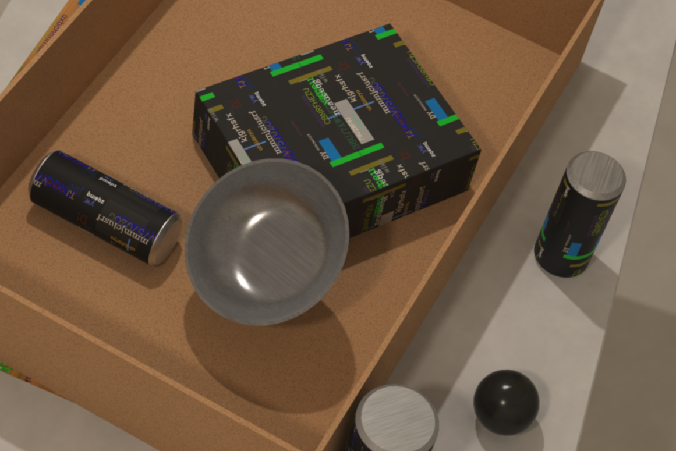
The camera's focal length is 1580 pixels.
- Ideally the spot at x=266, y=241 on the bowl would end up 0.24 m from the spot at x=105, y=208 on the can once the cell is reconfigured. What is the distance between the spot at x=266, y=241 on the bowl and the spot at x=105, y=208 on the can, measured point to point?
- 0.15 m
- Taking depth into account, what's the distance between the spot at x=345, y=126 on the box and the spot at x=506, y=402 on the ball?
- 0.3 m
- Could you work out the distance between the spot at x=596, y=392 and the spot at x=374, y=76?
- 0.79 m
